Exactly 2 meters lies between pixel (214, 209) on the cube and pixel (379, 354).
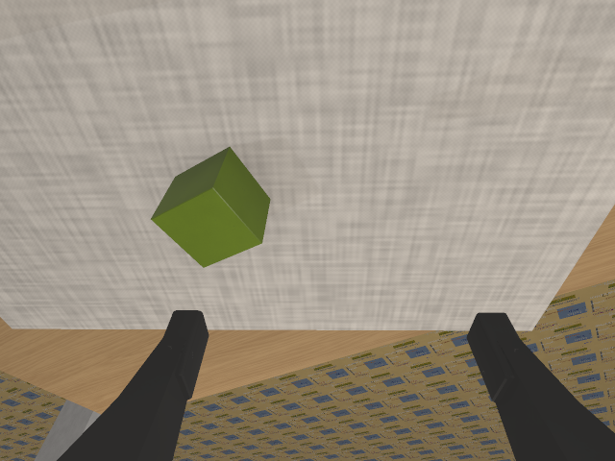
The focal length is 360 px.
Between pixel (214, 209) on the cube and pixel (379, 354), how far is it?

2 meters

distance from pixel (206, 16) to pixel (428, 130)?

0.163 meters

